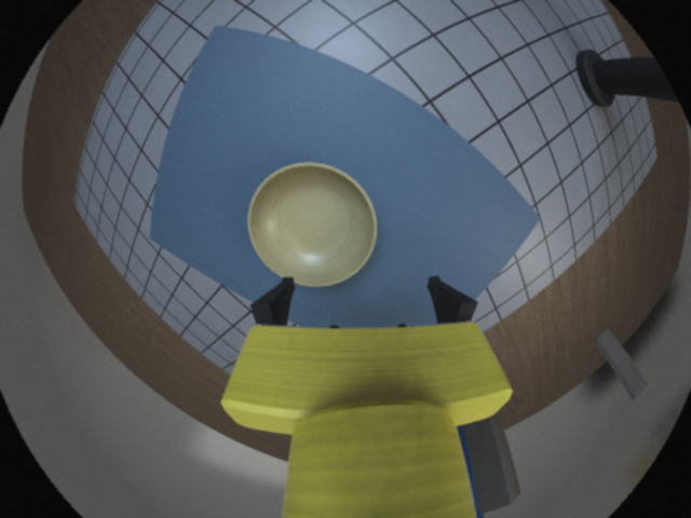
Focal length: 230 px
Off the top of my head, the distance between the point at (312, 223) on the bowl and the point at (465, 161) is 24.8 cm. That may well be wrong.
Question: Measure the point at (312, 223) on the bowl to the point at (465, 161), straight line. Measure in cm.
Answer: Somewhere around 18.3 cm.

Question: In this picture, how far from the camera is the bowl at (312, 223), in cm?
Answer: I'd say 24.9 cm.

